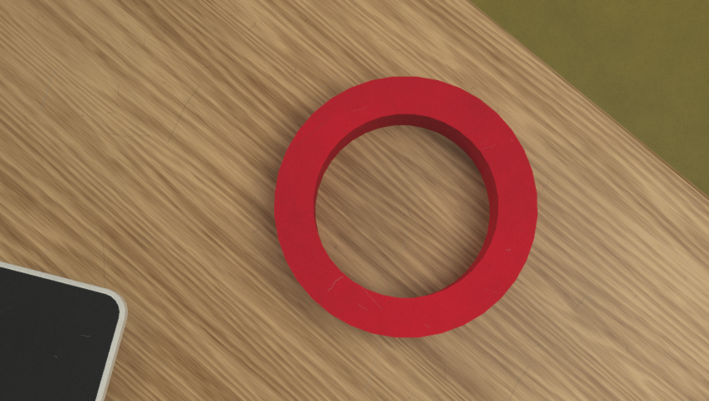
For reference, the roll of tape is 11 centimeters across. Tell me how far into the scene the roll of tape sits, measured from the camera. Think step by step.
Real span ≈ 11.0 cm (given)
Edges: (274, 206), (537, 206)
Span in pixels = 537 - 274 = 263 px
Focal length ≈ 910 px
Distance from the camera = focal length · real span / span in pixels = 910 · 11.0 / 263 = 38.1 cm
